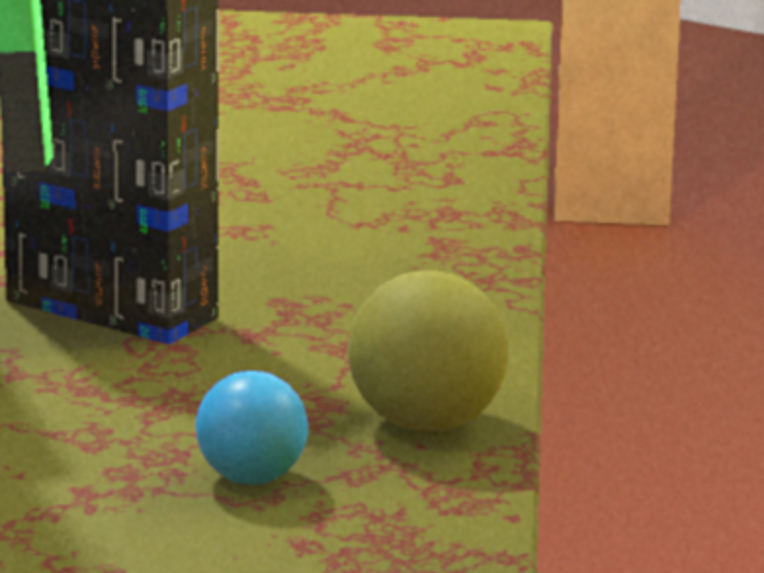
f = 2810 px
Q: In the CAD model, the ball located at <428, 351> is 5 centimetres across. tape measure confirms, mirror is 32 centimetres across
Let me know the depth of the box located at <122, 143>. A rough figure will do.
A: 97 centimetres
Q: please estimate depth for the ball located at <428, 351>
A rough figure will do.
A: 88 centimetres
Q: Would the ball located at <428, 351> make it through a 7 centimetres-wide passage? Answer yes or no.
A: yes
